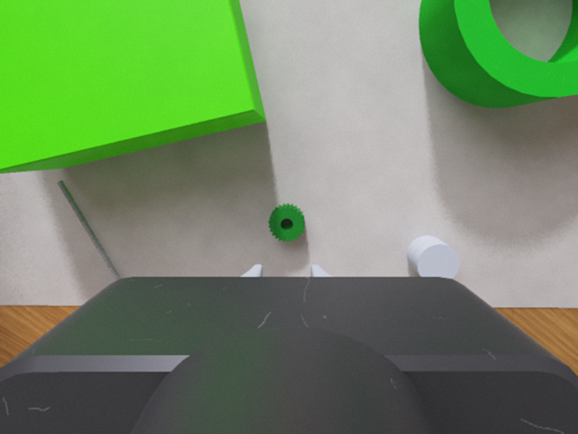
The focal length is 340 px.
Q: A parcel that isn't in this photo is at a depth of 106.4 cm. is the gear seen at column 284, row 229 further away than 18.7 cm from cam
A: Yes.
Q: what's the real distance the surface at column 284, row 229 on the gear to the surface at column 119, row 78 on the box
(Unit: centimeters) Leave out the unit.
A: 12.4
